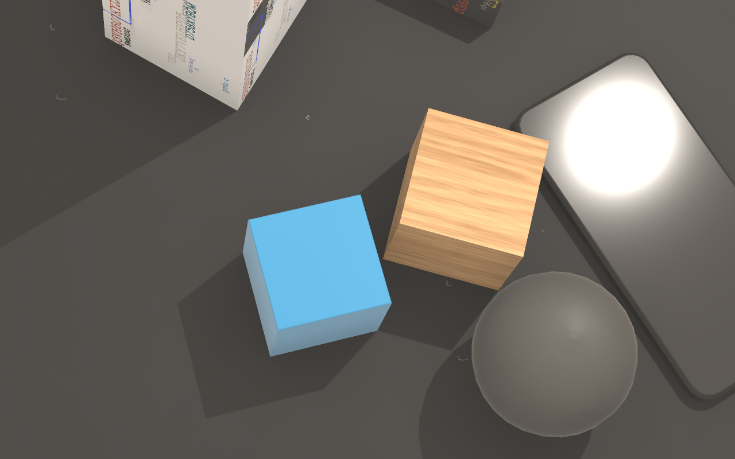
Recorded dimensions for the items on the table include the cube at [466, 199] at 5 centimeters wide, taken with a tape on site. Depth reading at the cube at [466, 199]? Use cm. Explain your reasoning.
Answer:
True size = 5.0 cm (as stated)
Endpoints: (403, 182), (532, 217)
Size in the image = √((532 - 403)² + (217 - 182)²) = 134 px
Focal length ≈ 1630 px
Distance = focal length · true size / size in the image = 1630 · 5.0 / 134 = 60.8 cm
